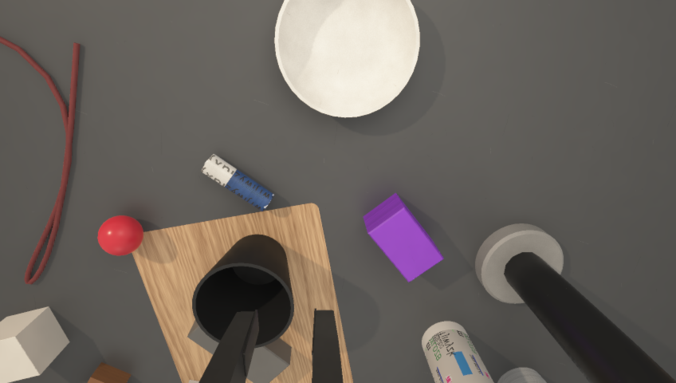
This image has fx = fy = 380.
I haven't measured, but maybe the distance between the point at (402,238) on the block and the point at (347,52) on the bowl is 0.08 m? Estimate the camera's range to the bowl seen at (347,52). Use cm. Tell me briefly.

It's about 34.6 centimeters away.

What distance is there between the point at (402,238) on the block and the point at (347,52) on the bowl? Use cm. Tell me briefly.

I'd say 18 centimeters.

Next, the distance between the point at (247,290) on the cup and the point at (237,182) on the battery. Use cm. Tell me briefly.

Looks like 12.2 centimeters.

